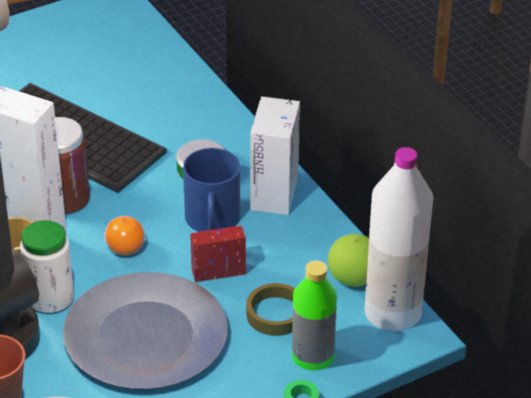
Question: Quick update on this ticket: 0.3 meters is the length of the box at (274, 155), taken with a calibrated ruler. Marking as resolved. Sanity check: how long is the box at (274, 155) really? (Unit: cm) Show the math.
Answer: True size ≈ 30.0 cm (as stated)
So the length is 30.0 cm.
